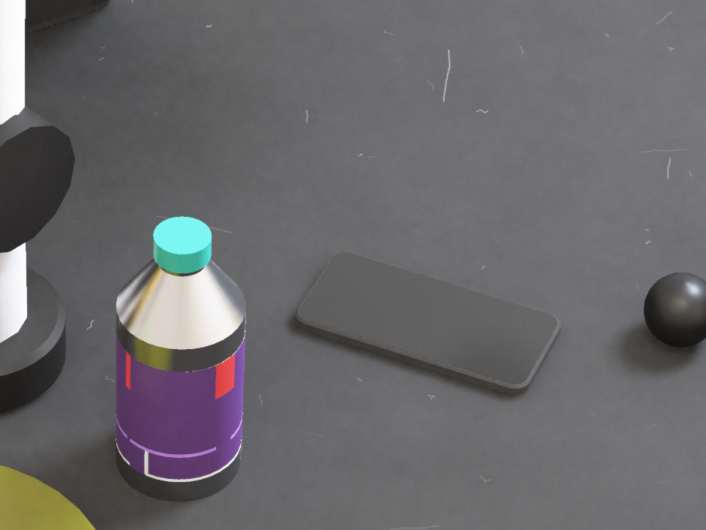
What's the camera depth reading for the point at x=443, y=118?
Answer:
2.1 m
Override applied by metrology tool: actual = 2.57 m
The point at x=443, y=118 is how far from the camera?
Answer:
2.57 m
